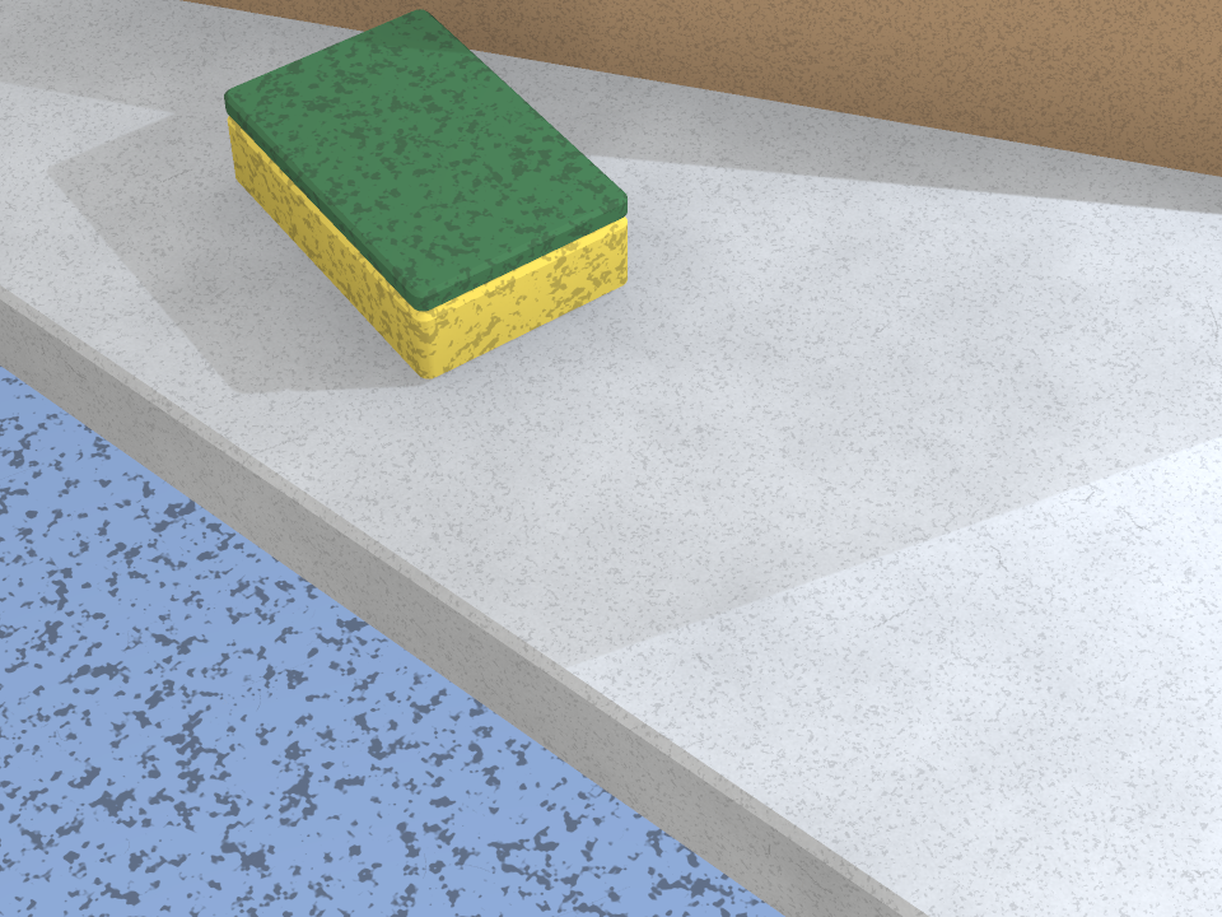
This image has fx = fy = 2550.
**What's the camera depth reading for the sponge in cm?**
Depth: 56.2 centimetres.

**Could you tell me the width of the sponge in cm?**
Probably around 6 centimetres.

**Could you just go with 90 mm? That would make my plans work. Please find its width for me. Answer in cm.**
About 6 centimetres across.

